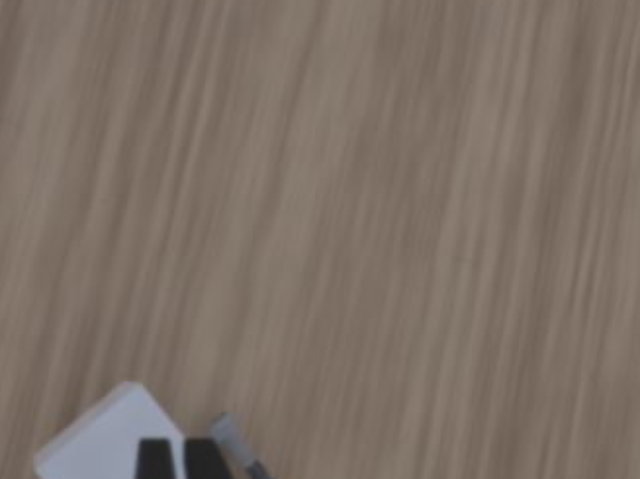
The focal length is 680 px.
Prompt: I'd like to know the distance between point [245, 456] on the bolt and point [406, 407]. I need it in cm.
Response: Close to 7 cm.

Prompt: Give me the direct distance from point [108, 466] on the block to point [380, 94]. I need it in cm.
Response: About 17 cm.

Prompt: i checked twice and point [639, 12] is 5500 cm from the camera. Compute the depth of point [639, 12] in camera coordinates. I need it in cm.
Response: That 5500 cm doesn't fit this picture. I'd estimate 33 cm.

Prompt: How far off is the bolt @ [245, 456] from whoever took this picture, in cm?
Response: It's about 22 cm away.

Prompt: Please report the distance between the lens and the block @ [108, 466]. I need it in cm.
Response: Approximately 18 cm.

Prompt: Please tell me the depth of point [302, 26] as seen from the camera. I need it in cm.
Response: It's roughly 27 cm from the lens.

